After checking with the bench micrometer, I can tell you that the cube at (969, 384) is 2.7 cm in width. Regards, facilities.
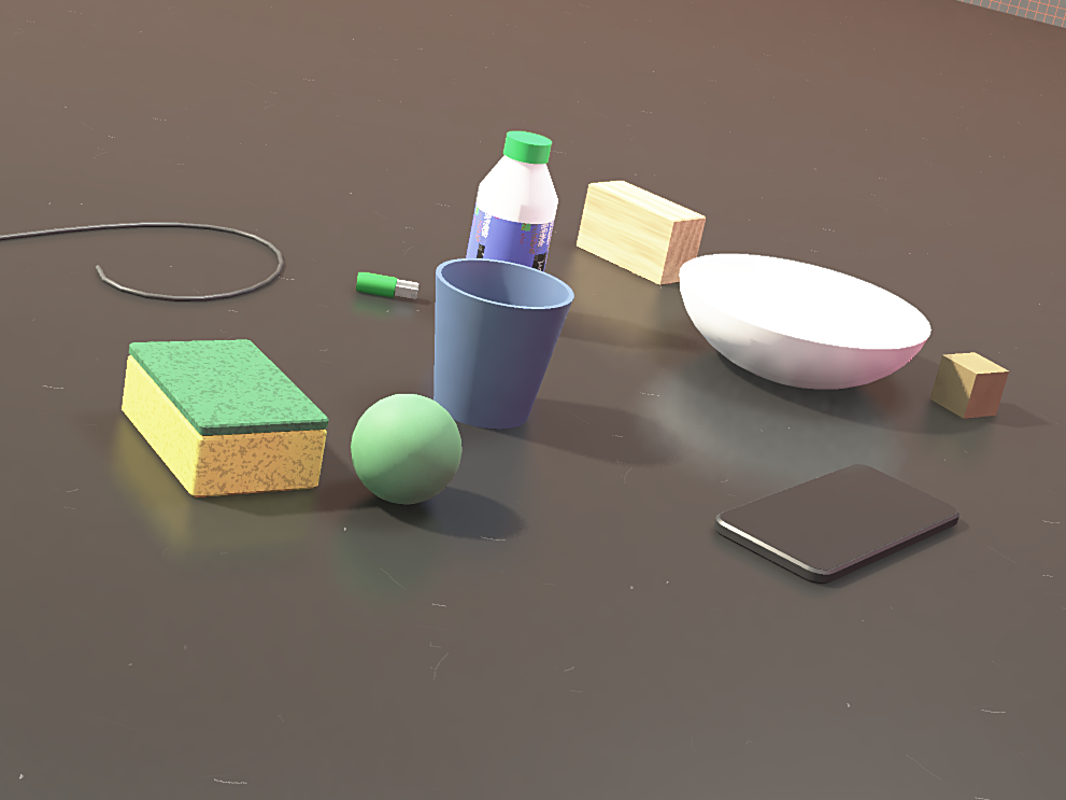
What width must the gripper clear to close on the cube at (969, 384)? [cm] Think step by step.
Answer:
Physical size ≈ 2.7 cm (from the question)
So the width is 2.7 cm.
